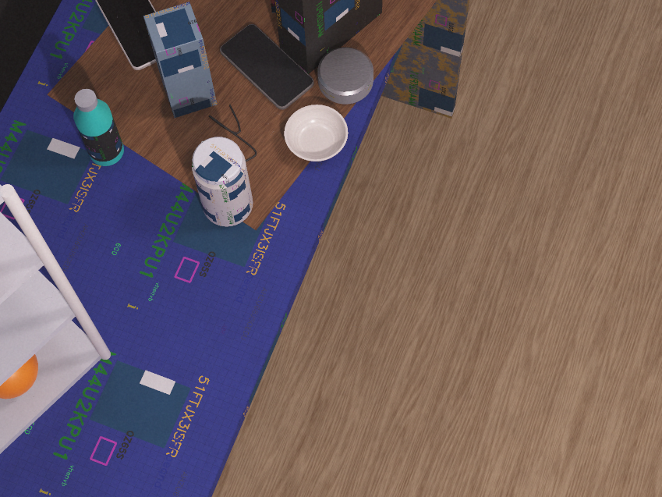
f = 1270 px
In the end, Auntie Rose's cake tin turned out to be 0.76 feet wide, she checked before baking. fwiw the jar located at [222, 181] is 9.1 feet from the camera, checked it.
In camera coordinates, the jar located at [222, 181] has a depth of 9.1 feet.
